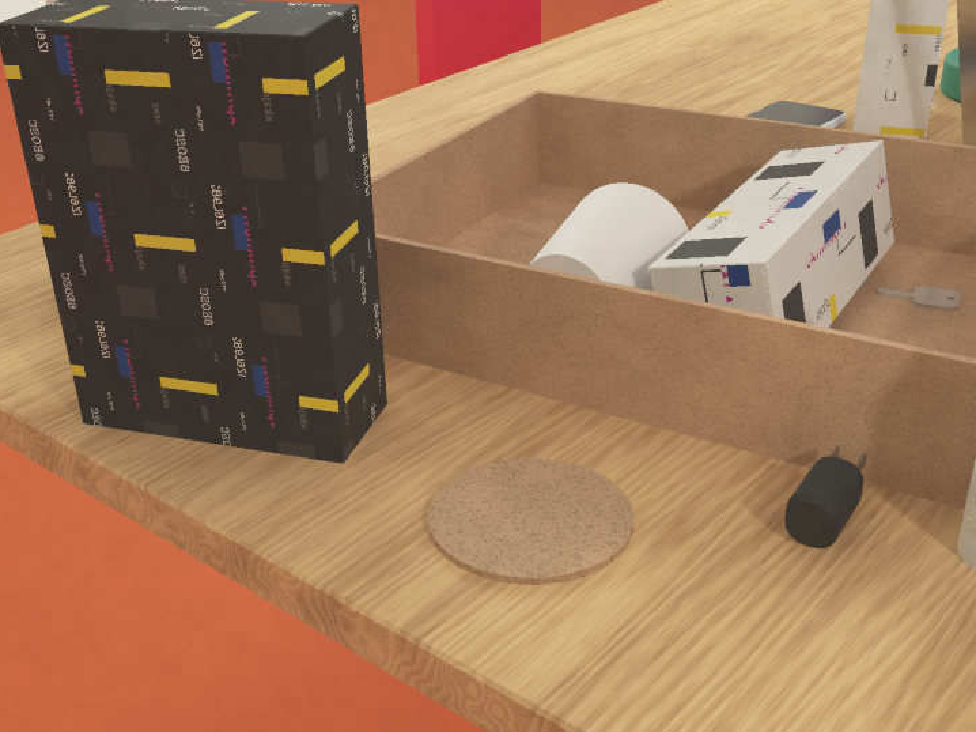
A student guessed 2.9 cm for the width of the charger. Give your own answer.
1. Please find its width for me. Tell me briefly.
Probably around 2.6 cm.
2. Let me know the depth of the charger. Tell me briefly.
About 52.8 cm.
